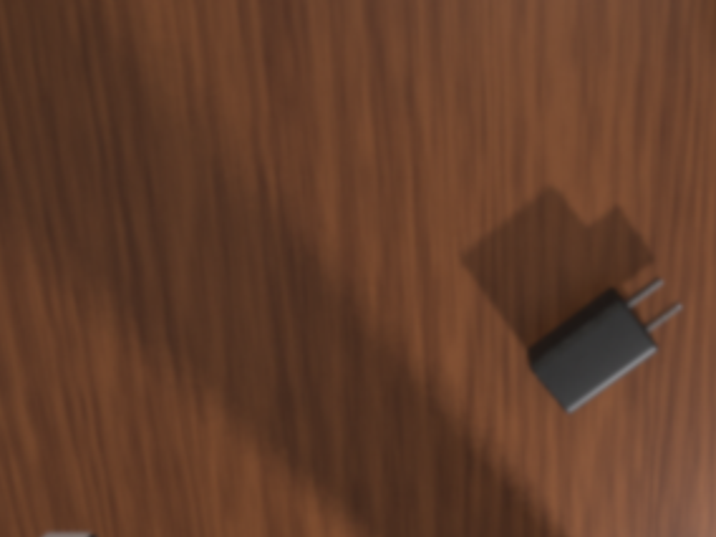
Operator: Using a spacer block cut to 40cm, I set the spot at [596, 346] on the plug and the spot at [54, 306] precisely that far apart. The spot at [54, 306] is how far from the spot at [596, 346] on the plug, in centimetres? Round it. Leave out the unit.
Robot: 40
